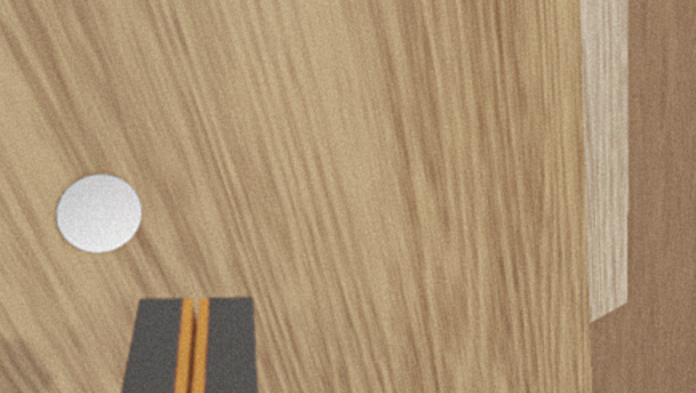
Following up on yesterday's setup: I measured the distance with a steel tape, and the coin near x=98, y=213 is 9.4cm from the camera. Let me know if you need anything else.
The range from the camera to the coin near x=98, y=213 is 9.4cm.
